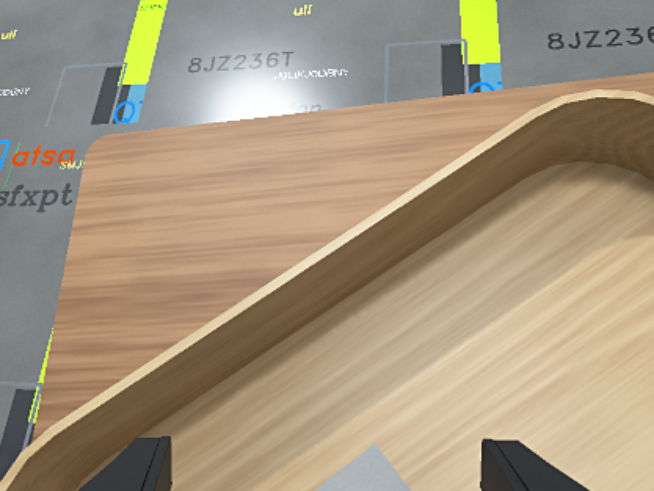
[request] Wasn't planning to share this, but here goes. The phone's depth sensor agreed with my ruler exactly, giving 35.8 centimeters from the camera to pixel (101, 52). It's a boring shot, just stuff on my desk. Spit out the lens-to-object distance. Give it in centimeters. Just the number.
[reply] 35.8
